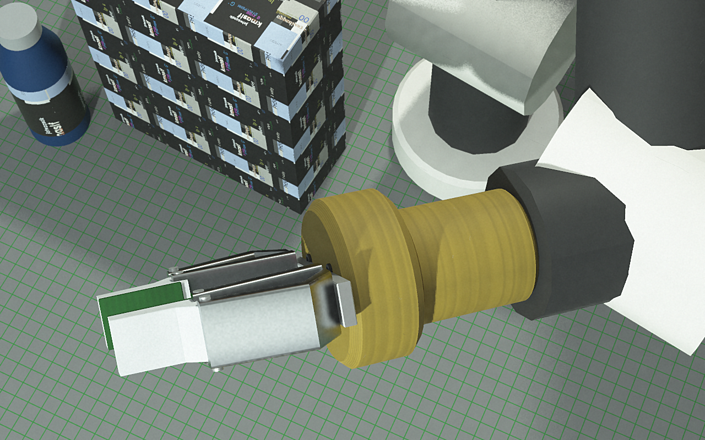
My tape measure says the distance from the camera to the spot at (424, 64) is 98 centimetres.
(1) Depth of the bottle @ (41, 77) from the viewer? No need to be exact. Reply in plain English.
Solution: The bottle @ (41, 77) is at a depth of 91 centimetres.
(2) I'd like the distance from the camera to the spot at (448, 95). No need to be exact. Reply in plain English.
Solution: Seen from the camera, the spot at (448, 95) lies at a depth of 89 centimetres.
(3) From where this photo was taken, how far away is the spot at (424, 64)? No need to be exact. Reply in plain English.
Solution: Seen from the camera, the spot at (424, 64) lies at a depth of 98 centimetres.
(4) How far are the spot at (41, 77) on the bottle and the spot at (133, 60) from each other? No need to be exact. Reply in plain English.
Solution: The spot at (41, 77) on the bottle and the spot at (133, 60) are 8 centimetres apart.
